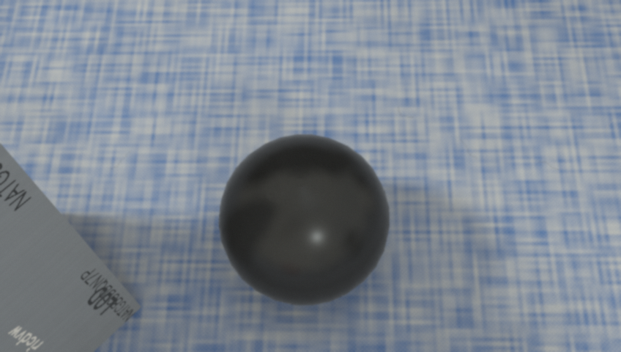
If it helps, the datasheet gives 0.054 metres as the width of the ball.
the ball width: 0.054 metres
